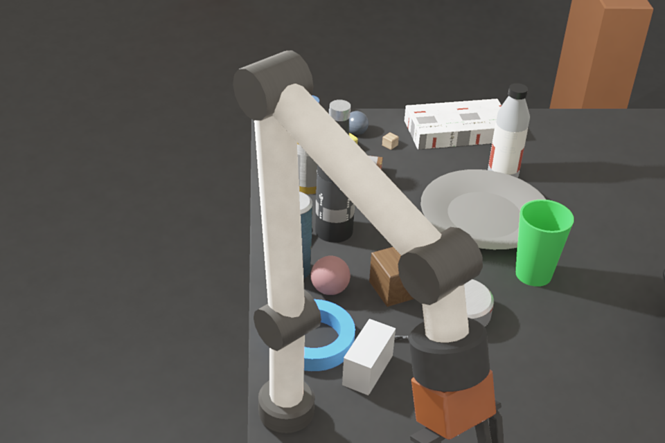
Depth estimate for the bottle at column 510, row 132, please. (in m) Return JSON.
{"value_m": 1.58}
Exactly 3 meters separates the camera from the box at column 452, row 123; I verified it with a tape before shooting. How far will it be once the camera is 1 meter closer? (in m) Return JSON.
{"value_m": 2}
